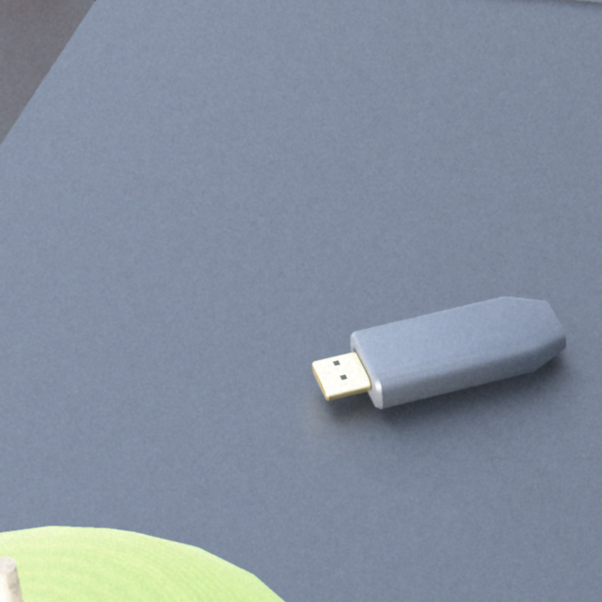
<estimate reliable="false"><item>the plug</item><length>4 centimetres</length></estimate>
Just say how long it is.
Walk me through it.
Depth ≈ 38.0 cm
Edge pixels: (317, 382), (561, 324)
Apparent span = √((561 − 317)² + (382 − 324)²) = 251 px
Focal length ≈ 2510 px
Physical span = depth × apparent span ÷ focal length = 38.0 × 251 ÷ 2510 = 3.8 cm
